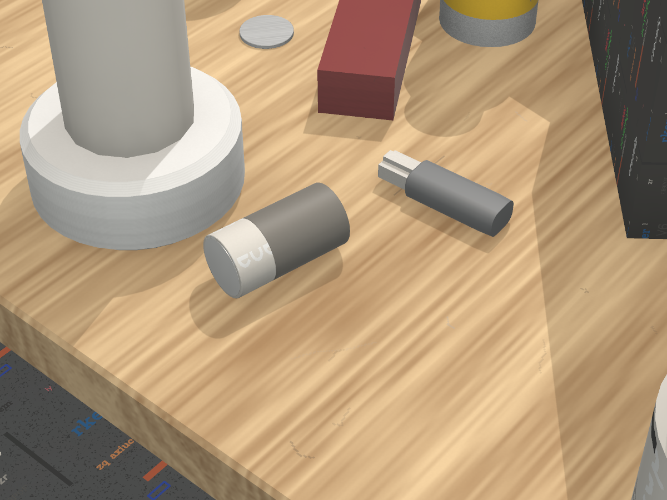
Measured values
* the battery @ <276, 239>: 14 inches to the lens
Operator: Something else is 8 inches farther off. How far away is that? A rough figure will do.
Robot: That would be 22 inches.
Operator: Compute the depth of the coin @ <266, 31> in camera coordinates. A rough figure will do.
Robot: It's 18 inches away.
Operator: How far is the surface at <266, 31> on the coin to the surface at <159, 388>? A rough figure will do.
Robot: I get 6 inches.
